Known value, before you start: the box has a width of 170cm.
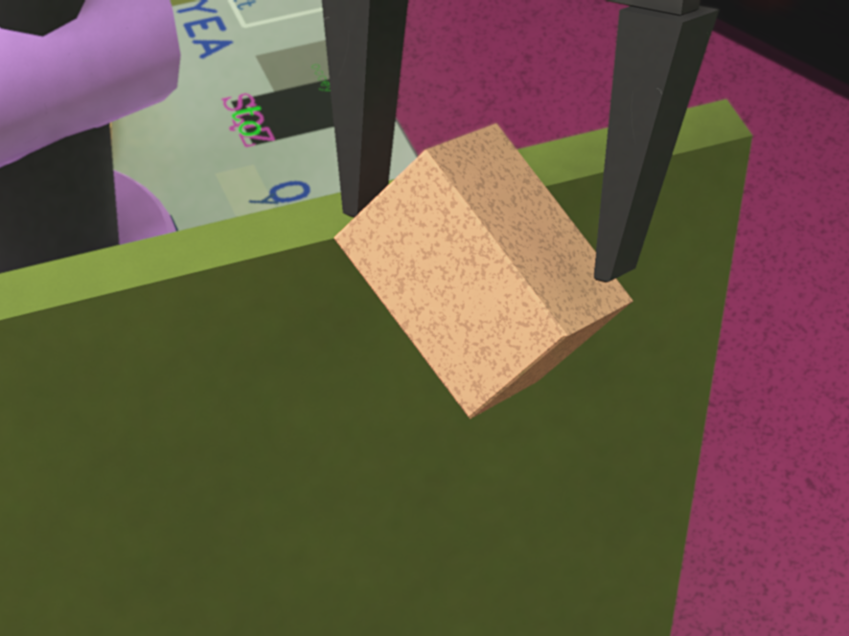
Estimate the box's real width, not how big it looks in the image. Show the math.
170cm can't be right, so I'll go by the picture.
Depth: about 73.7 cm
Edges: (401, 326), (559, 206)
Size in pixels = sqrt((559 - 401)^2 + (326 - 206)^2) = 198 px
Focal length: about 2550 px
True size = depth * size in pixels / focal length = 73.7 * 198 / 2550 = 5.7 cm
